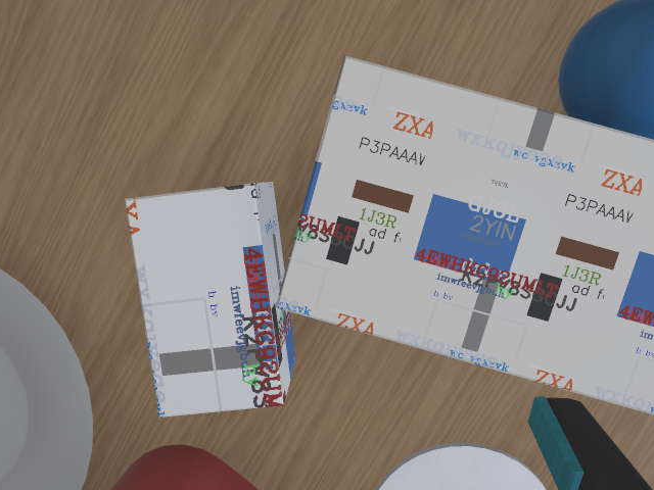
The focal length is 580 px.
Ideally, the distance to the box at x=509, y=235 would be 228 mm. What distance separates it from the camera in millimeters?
163
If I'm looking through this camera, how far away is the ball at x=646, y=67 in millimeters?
199
